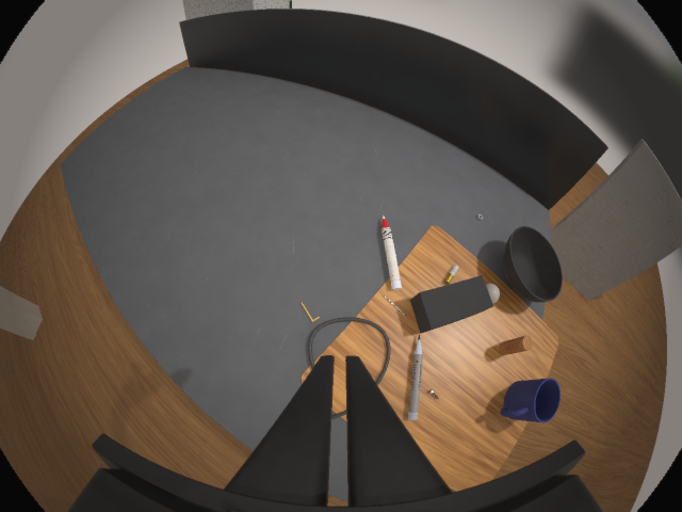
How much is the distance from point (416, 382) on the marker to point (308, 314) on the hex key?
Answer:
200 millimetres
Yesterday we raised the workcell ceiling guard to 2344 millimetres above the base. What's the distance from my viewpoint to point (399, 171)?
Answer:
536 millimetres
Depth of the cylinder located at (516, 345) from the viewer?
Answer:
321 millimetres
